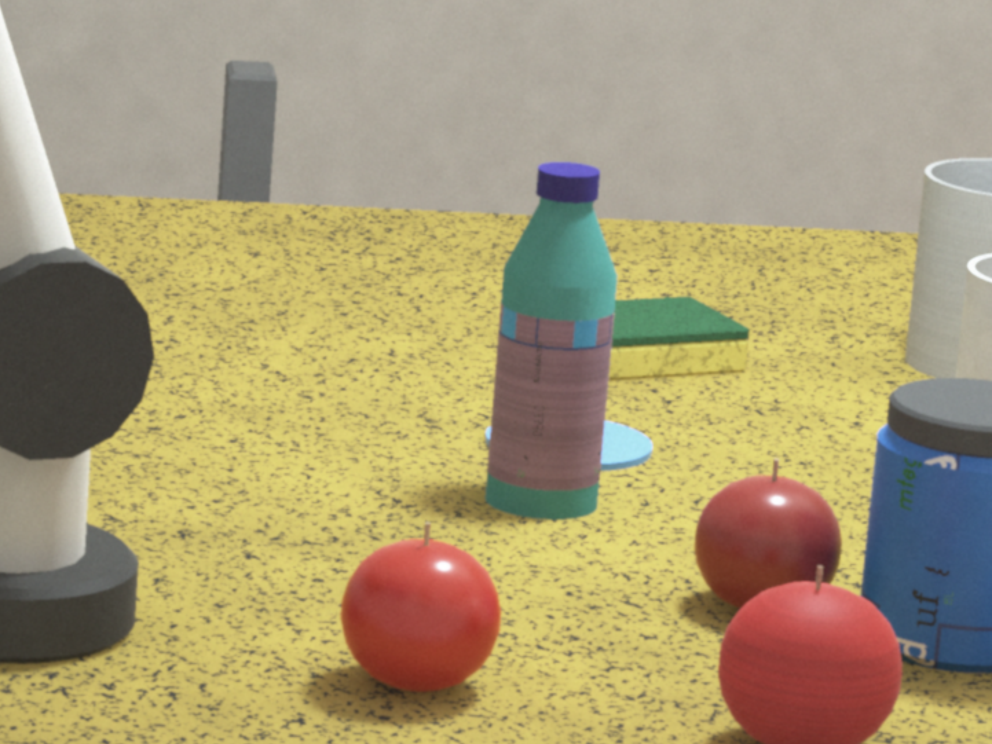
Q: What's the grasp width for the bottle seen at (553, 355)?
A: ~5 centimeters
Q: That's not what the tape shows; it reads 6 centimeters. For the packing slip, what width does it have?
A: 6 centimeters
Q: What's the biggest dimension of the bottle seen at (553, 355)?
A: ~19 centimeters
